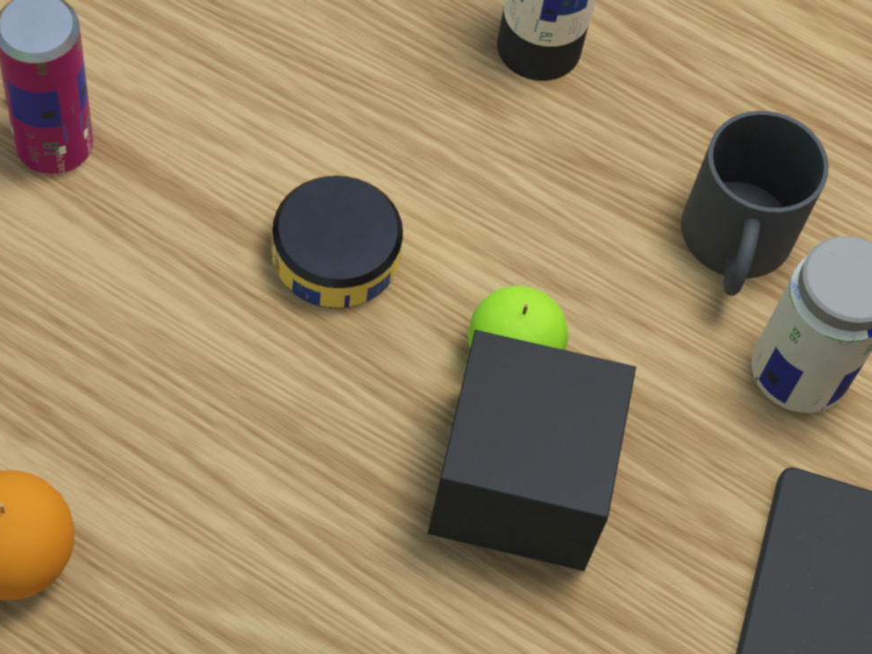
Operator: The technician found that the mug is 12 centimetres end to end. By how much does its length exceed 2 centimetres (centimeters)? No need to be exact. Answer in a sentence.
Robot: Going by the figure you gave, it's 10 centimetres.
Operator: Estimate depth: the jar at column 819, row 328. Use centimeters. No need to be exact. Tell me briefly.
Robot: 123 centimetres.
